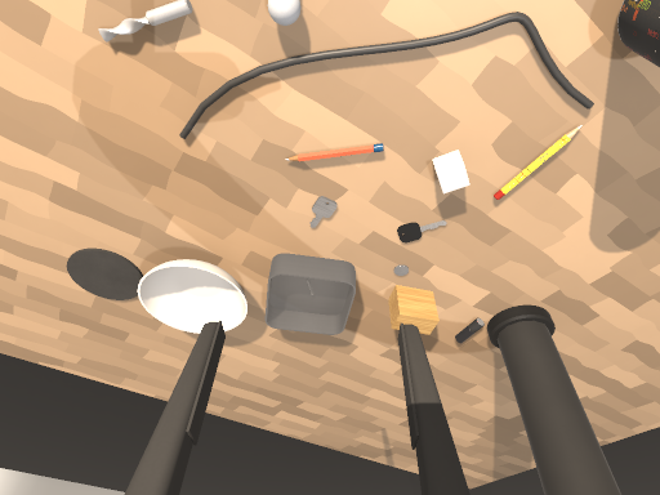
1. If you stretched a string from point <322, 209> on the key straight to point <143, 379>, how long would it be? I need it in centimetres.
52.2
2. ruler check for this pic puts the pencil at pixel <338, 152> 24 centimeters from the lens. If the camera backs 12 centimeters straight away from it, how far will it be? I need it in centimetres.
36
